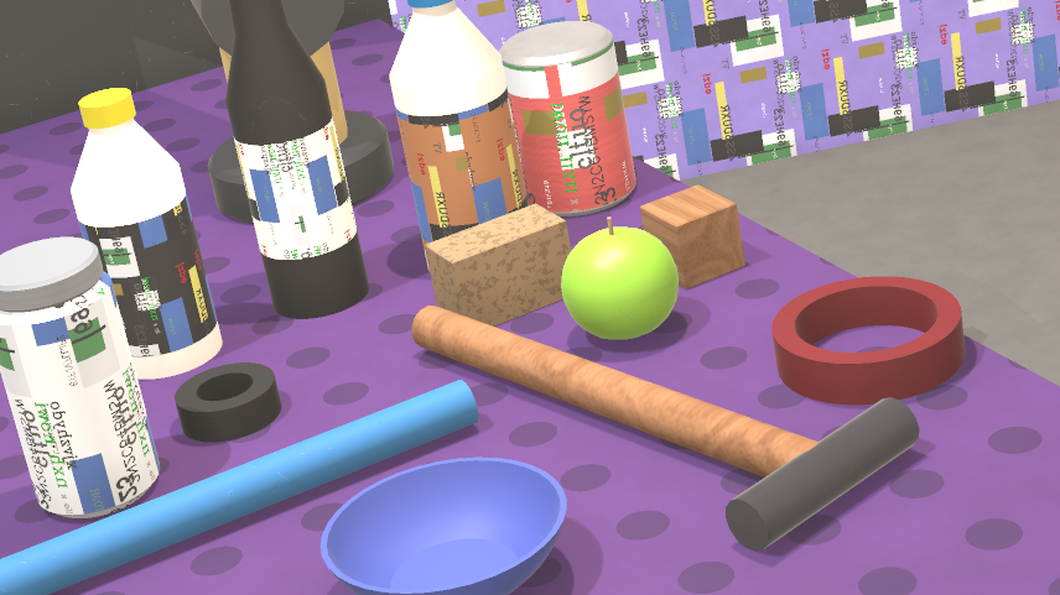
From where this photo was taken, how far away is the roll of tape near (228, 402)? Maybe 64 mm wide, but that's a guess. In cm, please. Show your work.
Real size ≈ 5.5 cm
Endpoints: (178, 414), (278, 390)
Size in pixels = sqrt((278 - 178)^2 + (414 - 390)^2) = 103 px
Focal length ≈ 2190 px
Depth = focal length * real size / size in pixels = 2190 * 5.5 / 103 = 116.9 cm
